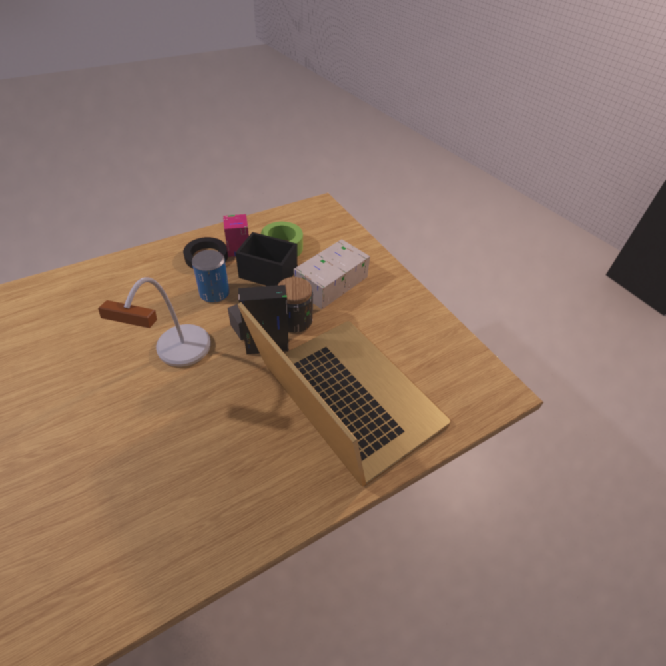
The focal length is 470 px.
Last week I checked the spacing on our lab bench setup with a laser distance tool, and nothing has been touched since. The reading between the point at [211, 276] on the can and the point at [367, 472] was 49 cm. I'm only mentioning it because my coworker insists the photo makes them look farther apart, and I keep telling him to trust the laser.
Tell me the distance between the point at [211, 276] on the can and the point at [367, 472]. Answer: 49 cm.
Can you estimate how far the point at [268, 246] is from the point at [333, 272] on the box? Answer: 18 cm.
